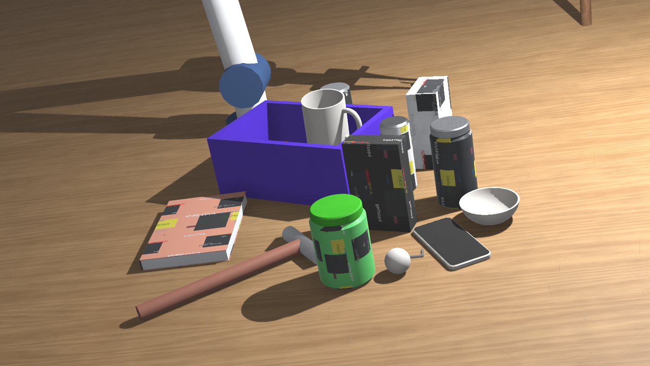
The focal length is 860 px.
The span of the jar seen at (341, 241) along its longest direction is 0.5 ft.
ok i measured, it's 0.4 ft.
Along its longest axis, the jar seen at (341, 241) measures 0.4 ft.
